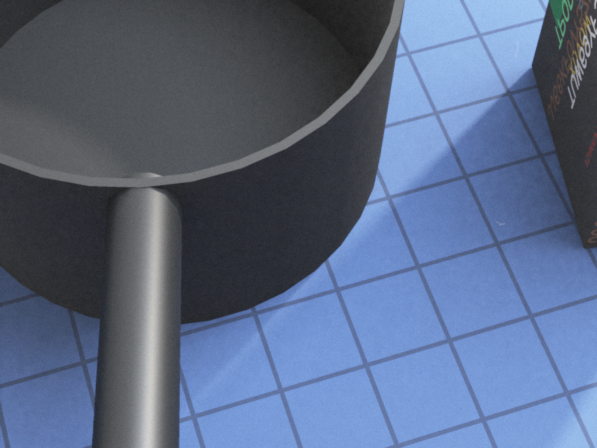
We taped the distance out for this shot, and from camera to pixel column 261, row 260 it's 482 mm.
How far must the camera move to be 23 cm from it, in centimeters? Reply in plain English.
It works out to 25.2 cm.
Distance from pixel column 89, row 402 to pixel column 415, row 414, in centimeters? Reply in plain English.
The vector from pixel column 415, row 414 to pixel column 89, row 402 has a length of 12.9 cm.
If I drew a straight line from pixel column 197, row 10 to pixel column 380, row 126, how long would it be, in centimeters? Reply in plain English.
In the real scene, pixel column 197, row 10 and pixel column 380, row 126 are separated by 13.7 cm, point to point.
